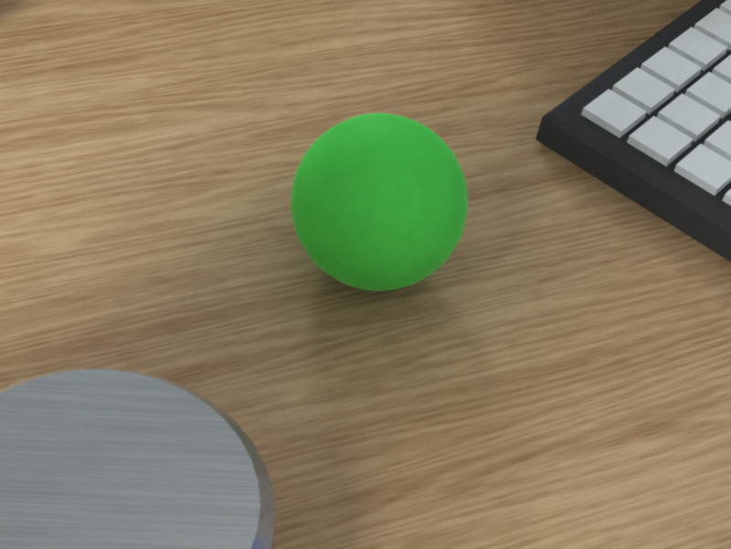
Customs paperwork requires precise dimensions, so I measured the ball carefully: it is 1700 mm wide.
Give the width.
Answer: Roughly 51 mm. The 1700 mm figure must have the wrong number or unit.
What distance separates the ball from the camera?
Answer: Close to 399 mm.
